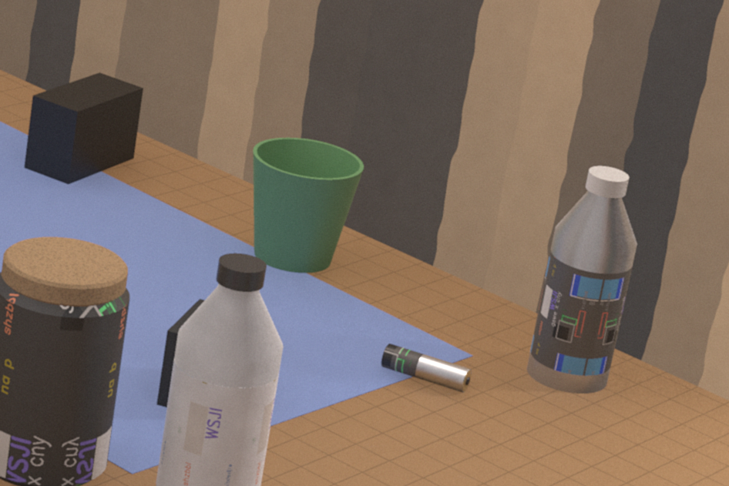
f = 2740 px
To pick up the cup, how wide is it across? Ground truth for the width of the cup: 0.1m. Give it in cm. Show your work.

Actual size = 10.0 cm (from the question)
There's nothing to calculate: the width is 10.0 cm.
